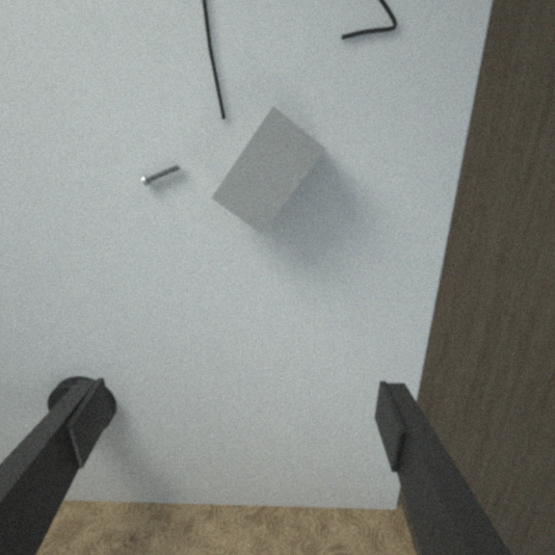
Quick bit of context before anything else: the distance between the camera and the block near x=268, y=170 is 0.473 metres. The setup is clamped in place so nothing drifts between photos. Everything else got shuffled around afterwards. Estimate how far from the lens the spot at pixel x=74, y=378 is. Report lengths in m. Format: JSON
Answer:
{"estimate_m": 0.688}
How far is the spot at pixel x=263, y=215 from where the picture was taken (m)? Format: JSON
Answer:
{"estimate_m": 0.495}
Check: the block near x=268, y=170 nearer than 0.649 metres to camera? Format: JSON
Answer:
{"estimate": true}
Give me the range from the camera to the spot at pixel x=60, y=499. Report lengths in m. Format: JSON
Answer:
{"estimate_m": 0.125}
